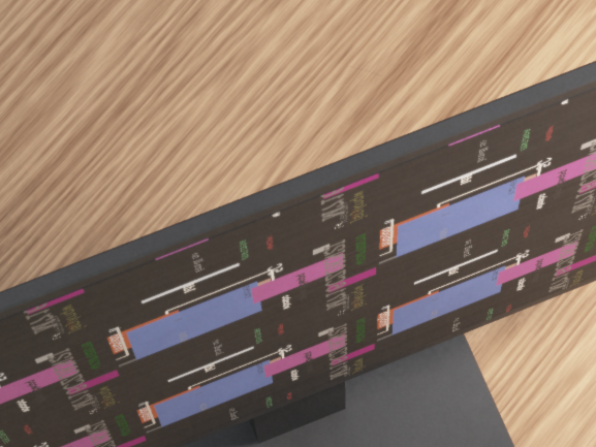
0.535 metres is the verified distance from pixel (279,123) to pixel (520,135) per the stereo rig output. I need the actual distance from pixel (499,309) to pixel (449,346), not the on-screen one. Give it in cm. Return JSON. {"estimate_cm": 15.3}
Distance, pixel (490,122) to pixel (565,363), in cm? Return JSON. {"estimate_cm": 51.7}
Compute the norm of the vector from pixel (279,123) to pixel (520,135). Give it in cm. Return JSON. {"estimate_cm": 53.5}
